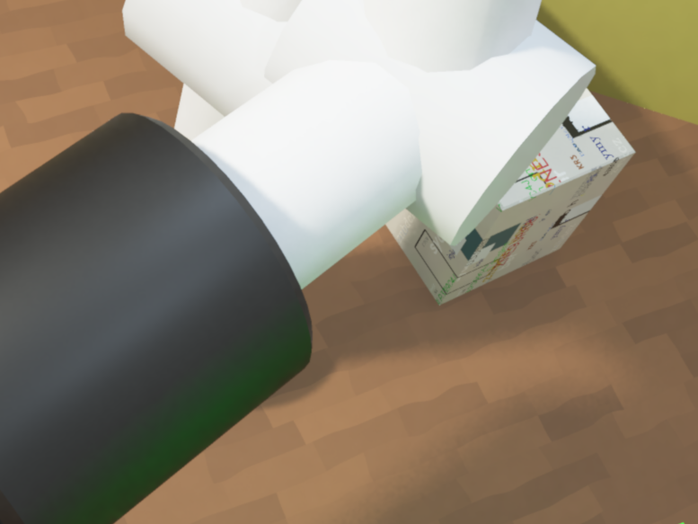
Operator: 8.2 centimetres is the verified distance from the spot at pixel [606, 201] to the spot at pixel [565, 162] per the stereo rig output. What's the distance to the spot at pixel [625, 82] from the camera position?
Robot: 46.4 centimetres.
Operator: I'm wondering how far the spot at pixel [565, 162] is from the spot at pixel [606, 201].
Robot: 8.2 centimetres.
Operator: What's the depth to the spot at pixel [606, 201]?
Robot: 44.7 centimetres.
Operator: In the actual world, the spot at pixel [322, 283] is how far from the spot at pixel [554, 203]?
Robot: 7.9 centimetres.
